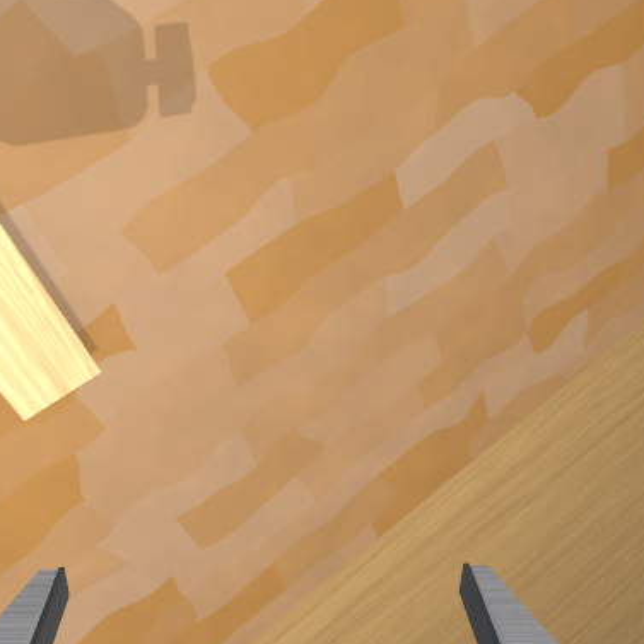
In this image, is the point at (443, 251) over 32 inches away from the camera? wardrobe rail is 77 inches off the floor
nope
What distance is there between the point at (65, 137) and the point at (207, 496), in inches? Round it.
11
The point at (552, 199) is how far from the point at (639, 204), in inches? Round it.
5
